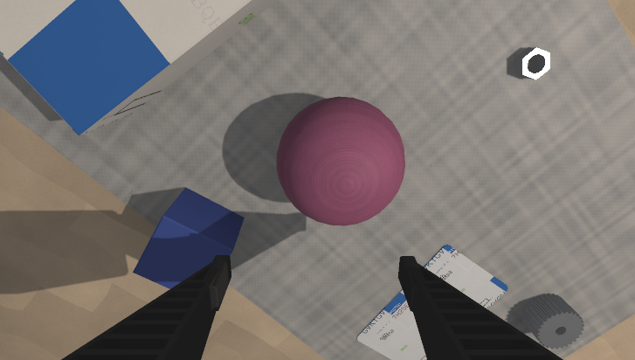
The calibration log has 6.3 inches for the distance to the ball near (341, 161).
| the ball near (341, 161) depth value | 6.3 inches. |
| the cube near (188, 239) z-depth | 7.8 inches. |
